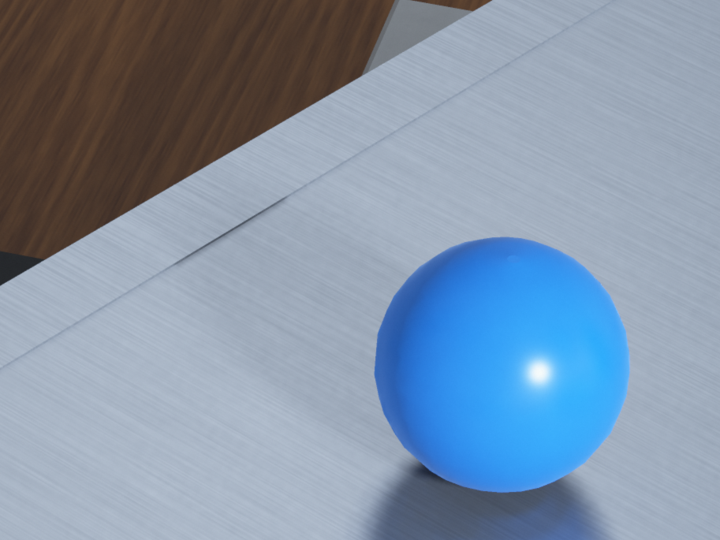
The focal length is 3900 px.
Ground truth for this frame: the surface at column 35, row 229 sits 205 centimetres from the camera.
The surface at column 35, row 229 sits 205 centimetres from the camera.
